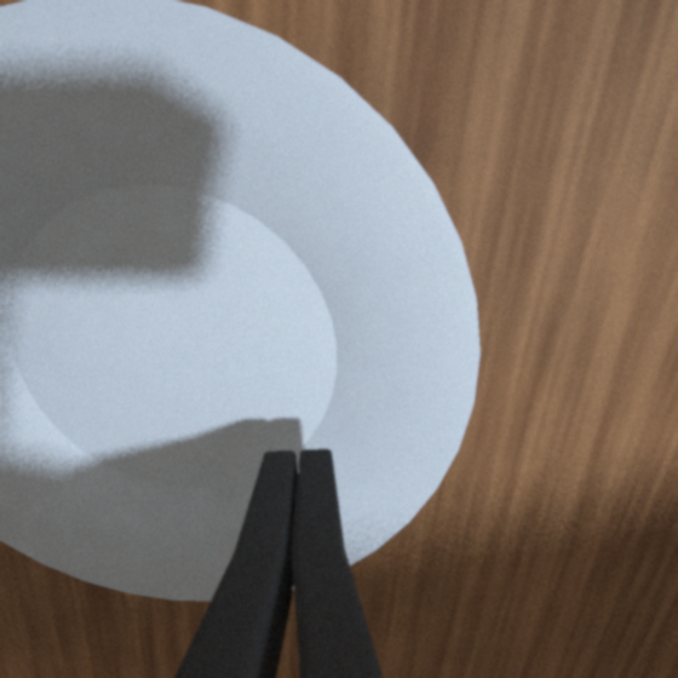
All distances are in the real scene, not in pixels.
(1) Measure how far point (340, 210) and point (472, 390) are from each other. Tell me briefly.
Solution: Around 51 mm, point to point.
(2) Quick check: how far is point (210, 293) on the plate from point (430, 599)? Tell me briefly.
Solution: 123 mm or so.
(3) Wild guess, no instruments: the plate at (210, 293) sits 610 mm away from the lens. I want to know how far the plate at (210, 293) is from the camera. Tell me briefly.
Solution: Somewhere near 112 mm.
